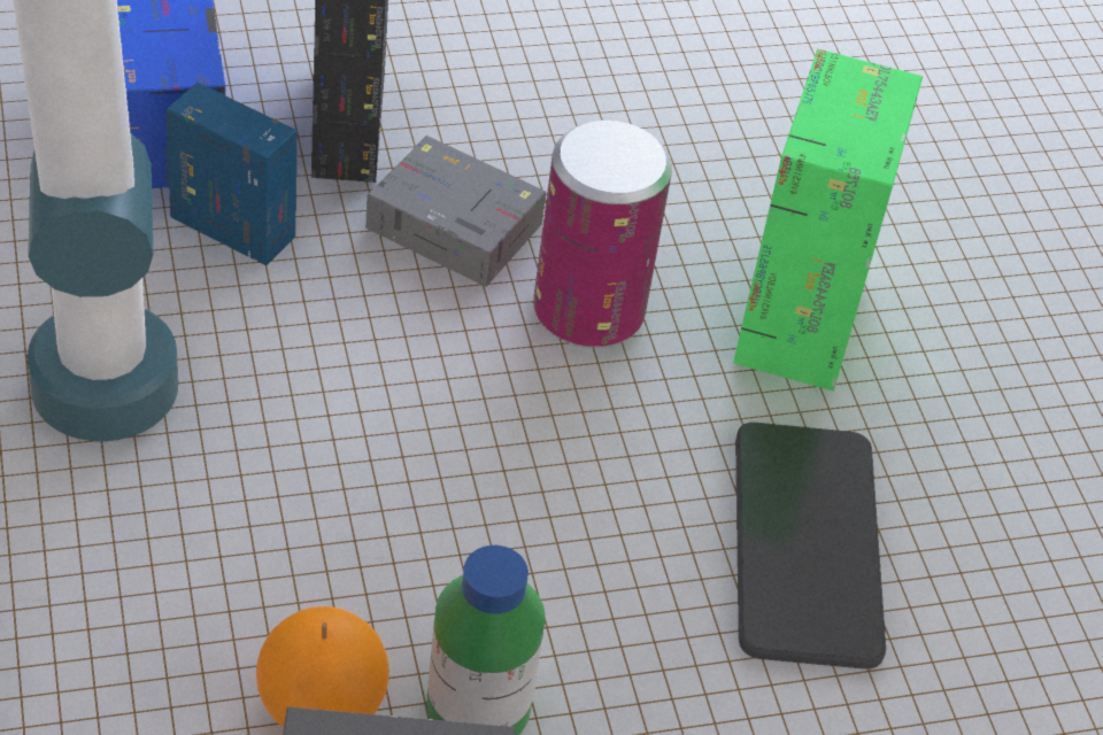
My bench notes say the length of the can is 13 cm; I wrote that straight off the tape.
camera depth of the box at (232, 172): 122 cm
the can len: 13 cm
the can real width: 6 cm
